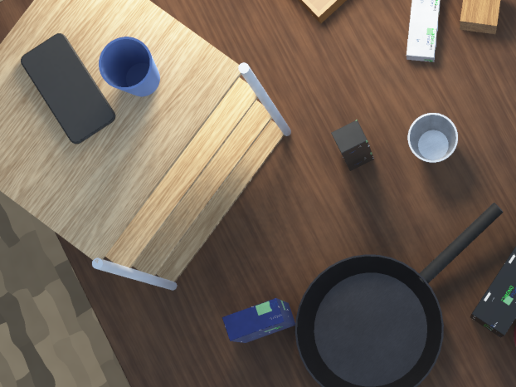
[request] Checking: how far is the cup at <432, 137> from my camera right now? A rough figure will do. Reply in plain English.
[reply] Roughly 2.4 m.
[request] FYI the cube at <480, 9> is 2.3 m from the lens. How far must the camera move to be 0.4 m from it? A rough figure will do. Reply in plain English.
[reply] That would be 1.9 m.
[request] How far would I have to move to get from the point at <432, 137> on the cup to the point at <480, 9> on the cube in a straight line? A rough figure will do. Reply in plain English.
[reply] I get 0.2 m.
